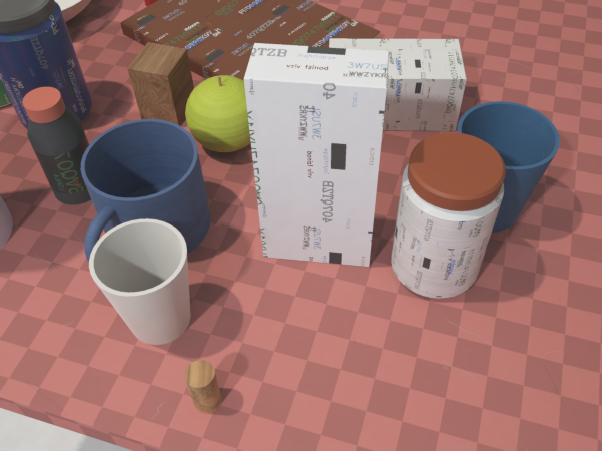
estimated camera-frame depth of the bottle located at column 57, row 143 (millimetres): 537
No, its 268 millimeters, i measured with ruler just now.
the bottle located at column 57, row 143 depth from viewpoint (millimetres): 268
